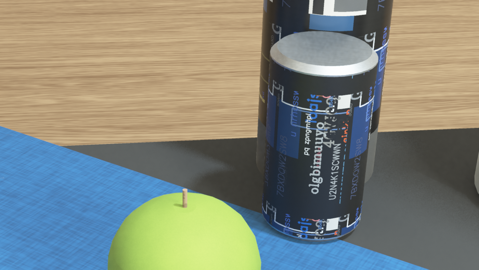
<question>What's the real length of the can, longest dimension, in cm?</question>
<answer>13 cm</answer>
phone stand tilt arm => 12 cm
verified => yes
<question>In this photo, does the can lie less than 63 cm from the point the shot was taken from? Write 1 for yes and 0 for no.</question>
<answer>1</answer>
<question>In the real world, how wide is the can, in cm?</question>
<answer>6 cm</answer>
